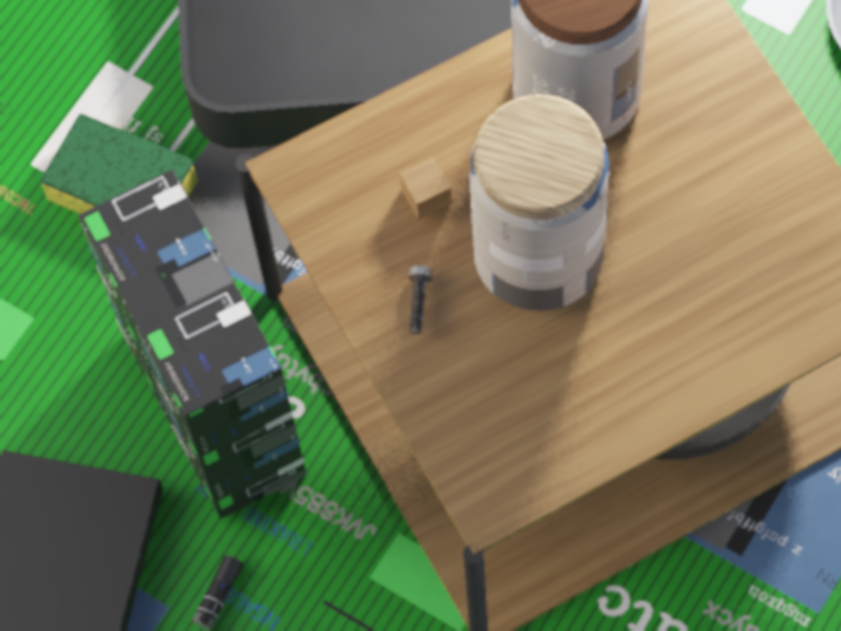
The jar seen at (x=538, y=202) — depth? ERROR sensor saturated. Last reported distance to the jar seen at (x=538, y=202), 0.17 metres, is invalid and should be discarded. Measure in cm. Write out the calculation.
Real span ≈ 7.7 cm
Edges: (472, 203), (605, 203)
Apparent span = 605 - 472 = 133 px
Focal length ≈ 2770 px
Depth = focal length * real span / apparent span = 2770 * 7.7 / 133 = 160.4 cm
